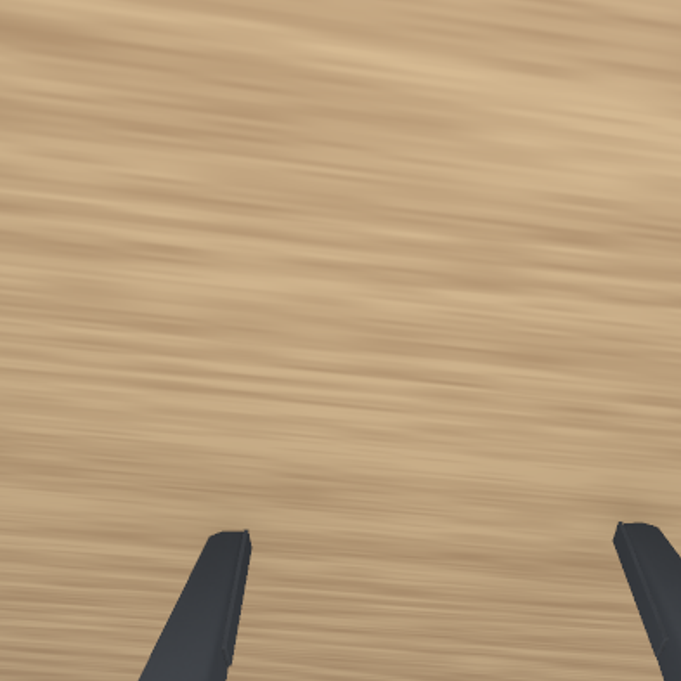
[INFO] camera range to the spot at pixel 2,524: 5 inches.
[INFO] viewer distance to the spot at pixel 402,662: 6 inches.
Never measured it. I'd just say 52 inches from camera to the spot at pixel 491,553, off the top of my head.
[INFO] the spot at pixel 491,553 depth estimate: 5 inches.
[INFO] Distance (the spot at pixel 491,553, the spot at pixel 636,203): 3 inches.
